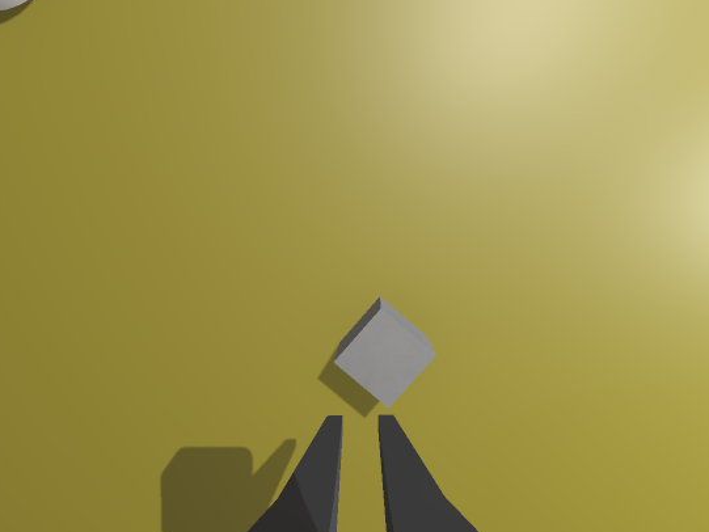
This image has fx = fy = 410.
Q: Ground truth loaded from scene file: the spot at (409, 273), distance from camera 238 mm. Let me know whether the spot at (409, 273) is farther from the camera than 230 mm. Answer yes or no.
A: yes
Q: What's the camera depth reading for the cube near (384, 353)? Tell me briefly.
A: Depth: 206 mm.
